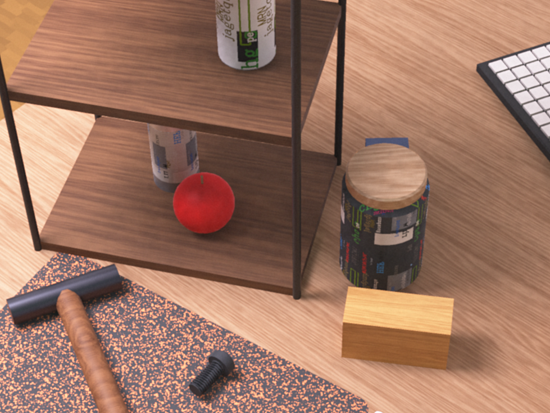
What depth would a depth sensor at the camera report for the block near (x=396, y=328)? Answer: Around 1.21 metres.
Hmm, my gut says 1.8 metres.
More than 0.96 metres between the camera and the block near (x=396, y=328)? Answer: Yes.
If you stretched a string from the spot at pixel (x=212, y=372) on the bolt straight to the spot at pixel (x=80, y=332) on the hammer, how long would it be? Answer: Around 0.13 metres.
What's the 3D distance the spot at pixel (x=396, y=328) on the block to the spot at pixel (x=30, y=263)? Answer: Around 0.39 metres.
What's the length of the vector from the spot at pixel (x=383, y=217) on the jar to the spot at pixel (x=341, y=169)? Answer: Around 0.21 metres.
